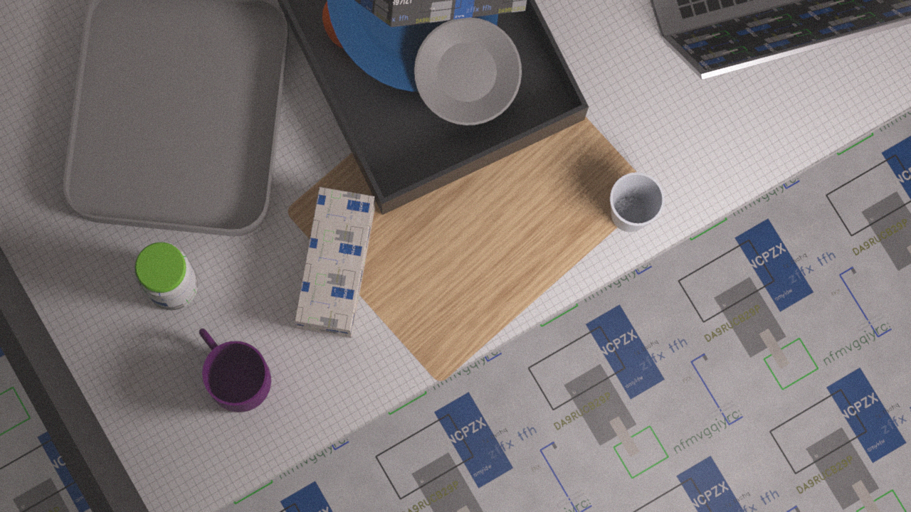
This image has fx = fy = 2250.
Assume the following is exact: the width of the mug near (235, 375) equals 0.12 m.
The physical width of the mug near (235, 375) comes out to 0.12 m.
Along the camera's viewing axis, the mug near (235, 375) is 3.91 m out.
